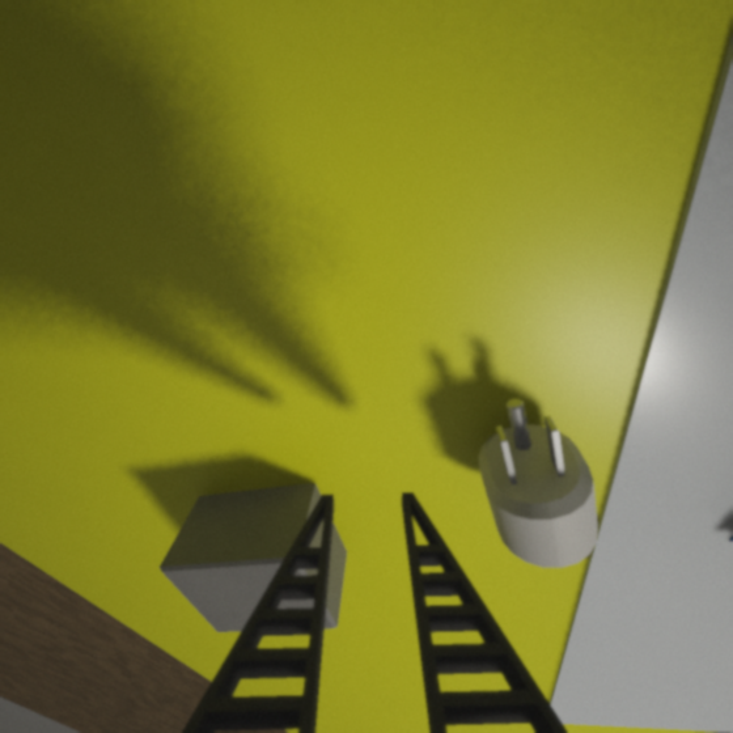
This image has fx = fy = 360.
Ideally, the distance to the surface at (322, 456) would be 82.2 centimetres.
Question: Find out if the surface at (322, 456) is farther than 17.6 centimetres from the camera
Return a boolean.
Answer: false

